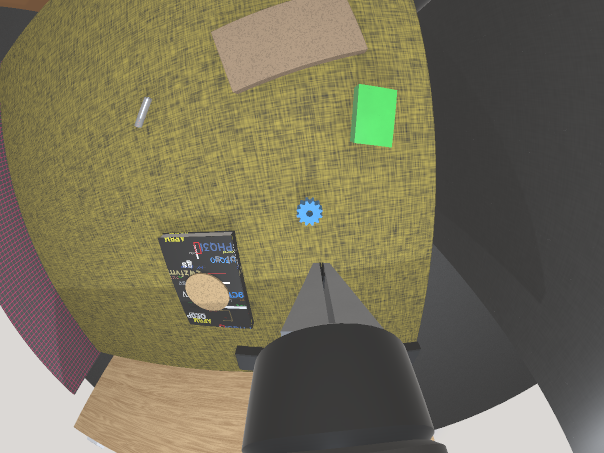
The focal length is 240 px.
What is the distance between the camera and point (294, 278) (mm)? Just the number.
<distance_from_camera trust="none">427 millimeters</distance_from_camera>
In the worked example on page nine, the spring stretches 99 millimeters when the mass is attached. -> 428
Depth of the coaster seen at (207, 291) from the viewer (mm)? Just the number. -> 419
